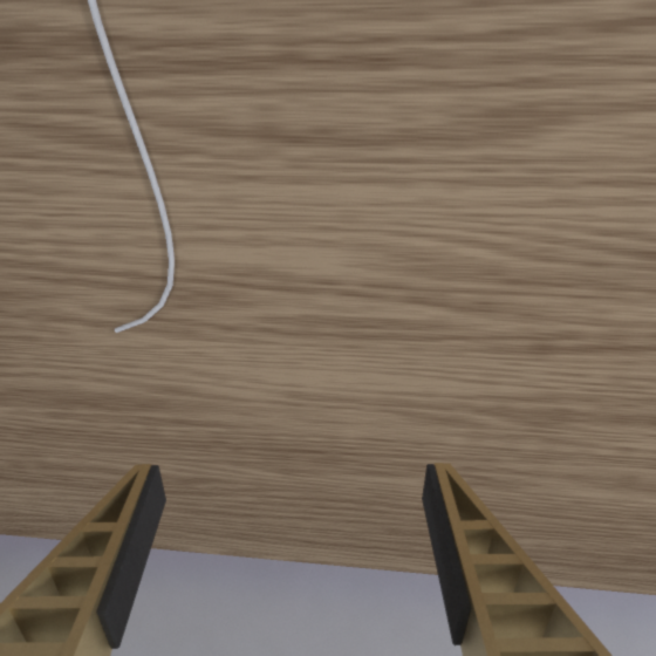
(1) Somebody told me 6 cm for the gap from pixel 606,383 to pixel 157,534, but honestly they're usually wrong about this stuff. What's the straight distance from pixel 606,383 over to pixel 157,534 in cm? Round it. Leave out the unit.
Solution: 44
